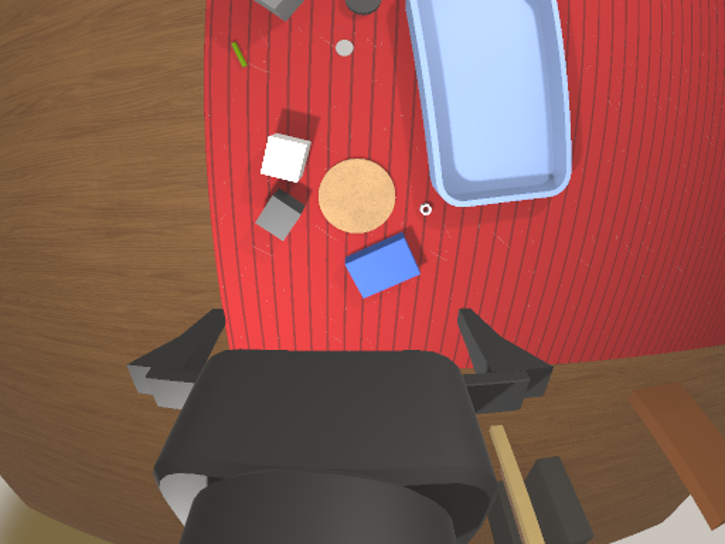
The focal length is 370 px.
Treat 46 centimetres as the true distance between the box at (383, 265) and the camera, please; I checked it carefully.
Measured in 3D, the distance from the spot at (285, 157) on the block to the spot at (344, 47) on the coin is 15 centimetres.
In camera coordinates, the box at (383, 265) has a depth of 46 centimetres.
